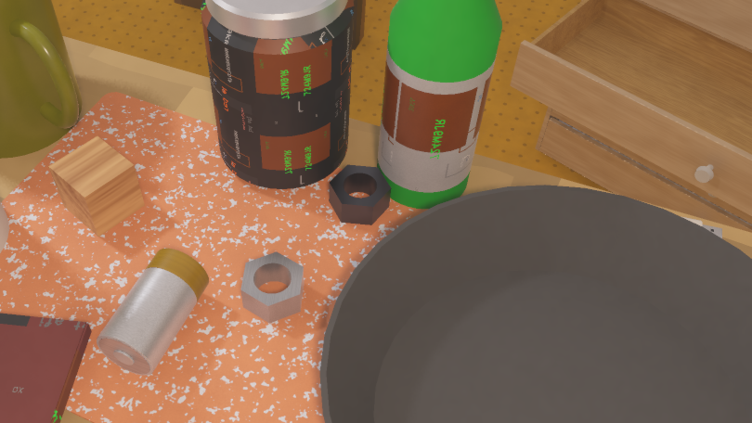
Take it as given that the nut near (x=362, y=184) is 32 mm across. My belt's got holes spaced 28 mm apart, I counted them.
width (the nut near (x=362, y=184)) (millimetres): 32
